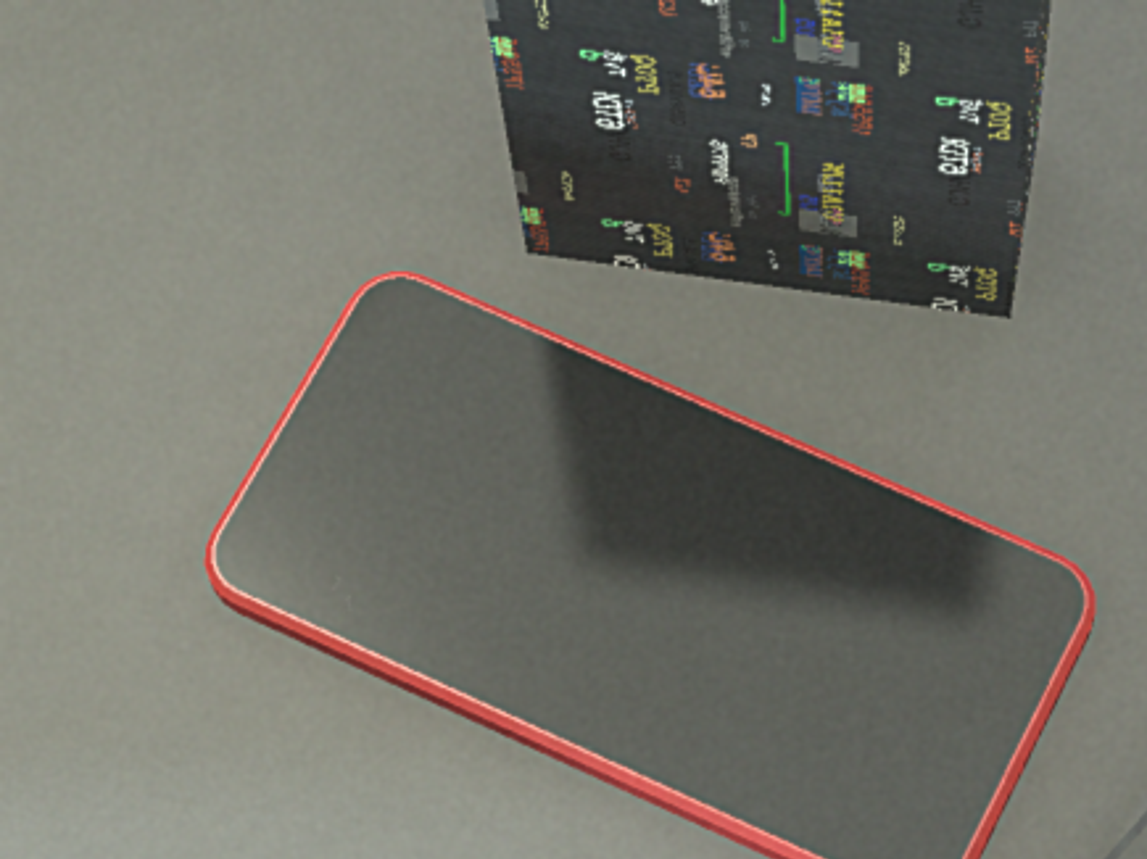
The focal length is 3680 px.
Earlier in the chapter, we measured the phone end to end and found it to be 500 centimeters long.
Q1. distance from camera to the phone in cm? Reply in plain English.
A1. Approximately 64.6 centimeters.

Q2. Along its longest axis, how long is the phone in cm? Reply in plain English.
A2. That 500 centimeters doesn't fit this picture. I'd estimate 14.7 centimeters.

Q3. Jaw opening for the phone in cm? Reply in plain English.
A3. roughly 7.1 centimeters

